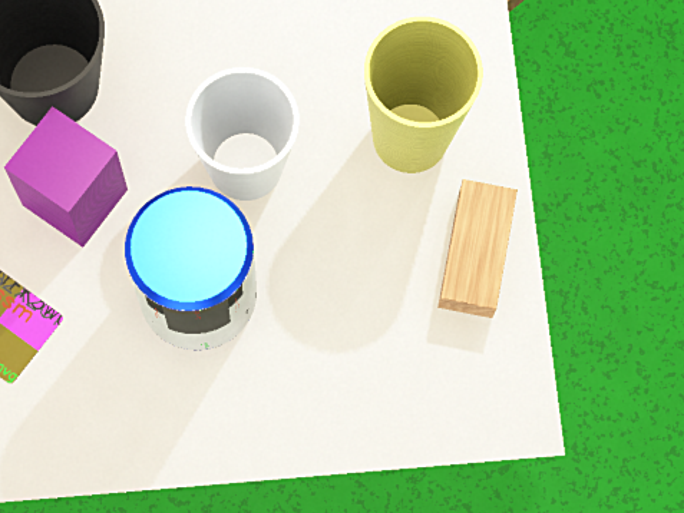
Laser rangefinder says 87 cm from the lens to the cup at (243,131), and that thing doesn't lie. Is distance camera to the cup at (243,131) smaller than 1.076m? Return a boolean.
true
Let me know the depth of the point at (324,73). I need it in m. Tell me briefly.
The camera is 0.886m from the point at (324,73).
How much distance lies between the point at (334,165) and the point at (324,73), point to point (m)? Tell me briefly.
Straight line: 0.049m.
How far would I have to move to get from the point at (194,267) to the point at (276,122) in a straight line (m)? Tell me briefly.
0.109m
